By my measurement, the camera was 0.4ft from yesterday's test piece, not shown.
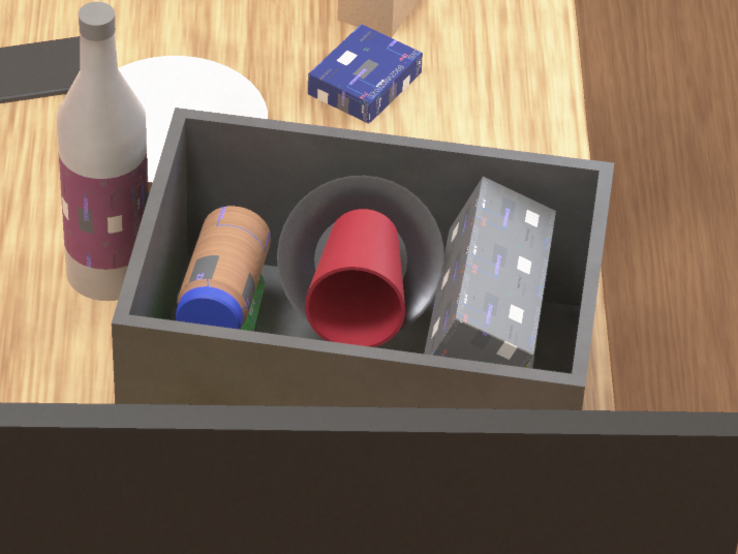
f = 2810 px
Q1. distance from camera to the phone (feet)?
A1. 8.8ft

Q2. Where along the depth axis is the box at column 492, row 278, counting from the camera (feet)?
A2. 7.5ft

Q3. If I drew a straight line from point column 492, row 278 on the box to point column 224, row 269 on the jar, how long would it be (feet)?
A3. 0.7ft

